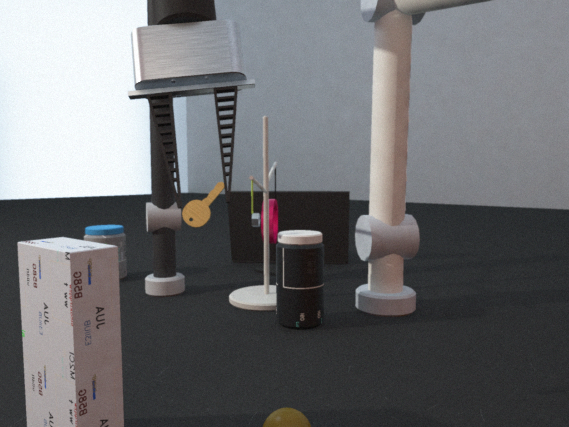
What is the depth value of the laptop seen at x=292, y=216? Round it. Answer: About 47 inches.
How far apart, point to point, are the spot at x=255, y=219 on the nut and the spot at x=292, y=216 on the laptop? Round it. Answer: Estimated: 20 inches.
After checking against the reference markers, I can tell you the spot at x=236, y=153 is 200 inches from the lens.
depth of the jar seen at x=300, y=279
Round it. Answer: 27 inches from the camera.
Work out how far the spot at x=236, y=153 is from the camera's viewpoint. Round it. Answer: 200 inches from the camera.
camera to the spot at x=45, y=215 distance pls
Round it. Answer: It's 104 inches away.
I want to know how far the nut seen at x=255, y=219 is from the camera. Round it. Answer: 27 inches.
